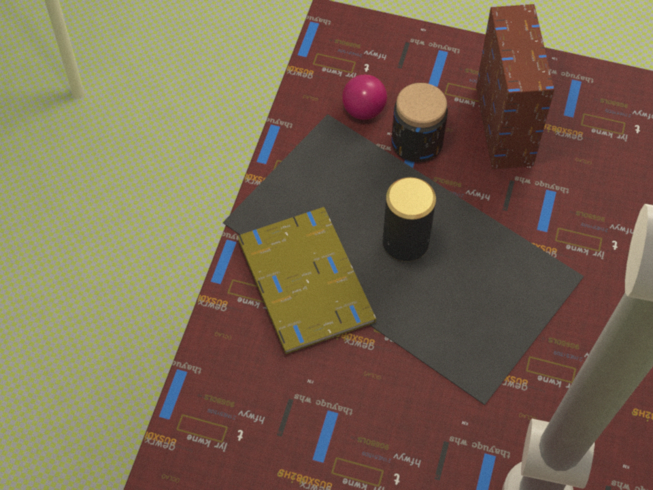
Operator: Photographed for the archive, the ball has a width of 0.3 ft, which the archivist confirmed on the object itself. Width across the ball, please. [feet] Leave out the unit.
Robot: 0.3
